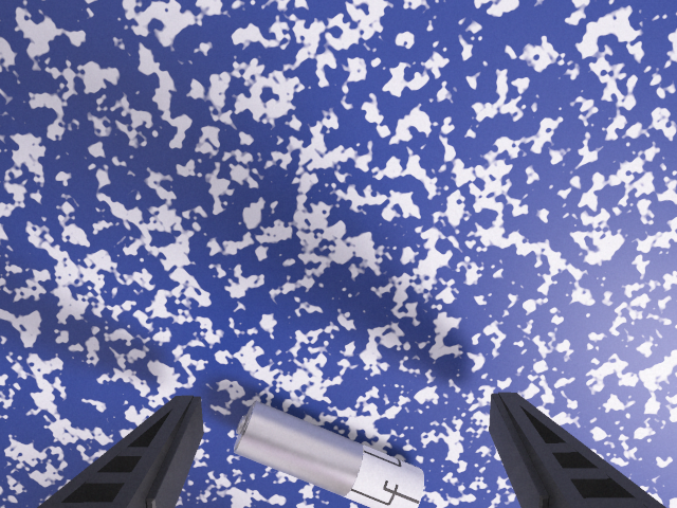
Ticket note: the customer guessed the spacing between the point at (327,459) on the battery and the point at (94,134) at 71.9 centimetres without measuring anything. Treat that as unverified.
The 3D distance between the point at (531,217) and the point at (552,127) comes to 2.2 centimetres.
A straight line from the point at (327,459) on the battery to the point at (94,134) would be 9.9 centimetres long.
